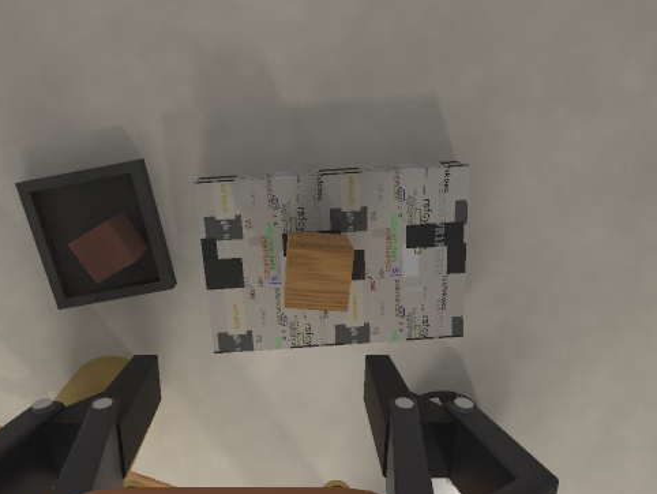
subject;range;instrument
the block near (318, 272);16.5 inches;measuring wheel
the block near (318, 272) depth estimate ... 16.5 inches
